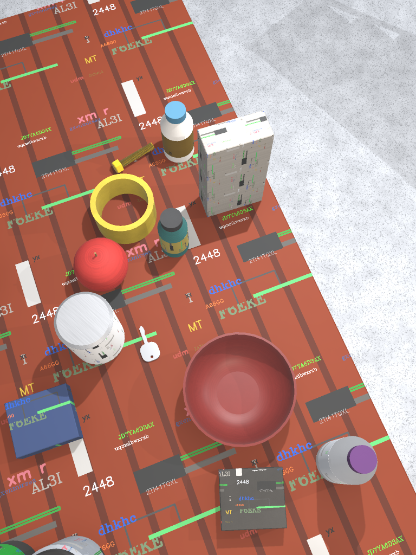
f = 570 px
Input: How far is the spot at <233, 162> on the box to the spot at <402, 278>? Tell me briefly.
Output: That's roughly 927 millimeters.
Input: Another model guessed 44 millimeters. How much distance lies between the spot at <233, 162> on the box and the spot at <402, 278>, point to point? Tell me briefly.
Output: That's roughly 927 millimeters.
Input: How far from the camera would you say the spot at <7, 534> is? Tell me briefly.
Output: I'd say 732 millimeters.
